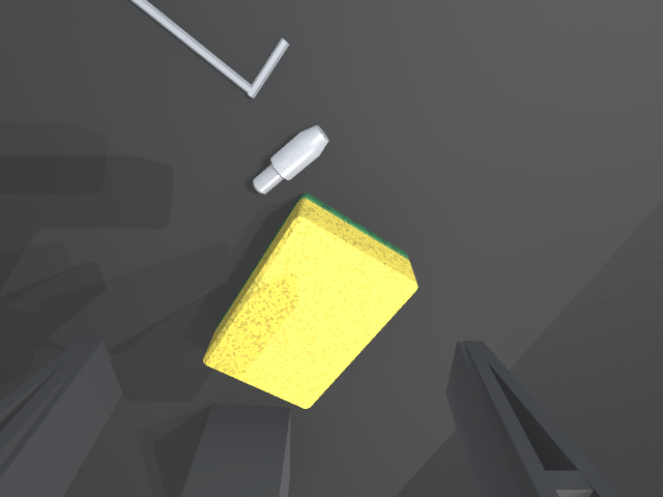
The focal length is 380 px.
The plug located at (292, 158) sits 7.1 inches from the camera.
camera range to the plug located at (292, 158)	7.1 inches
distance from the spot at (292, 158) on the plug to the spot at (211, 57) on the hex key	2.2 inches
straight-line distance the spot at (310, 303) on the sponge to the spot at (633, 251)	47.3 inches
